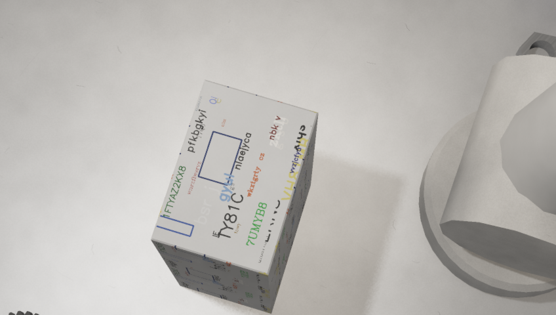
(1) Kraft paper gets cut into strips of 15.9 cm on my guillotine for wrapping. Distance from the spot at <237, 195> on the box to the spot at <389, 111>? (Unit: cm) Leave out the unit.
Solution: 21.2
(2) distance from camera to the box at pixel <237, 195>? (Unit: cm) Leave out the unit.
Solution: 56.4
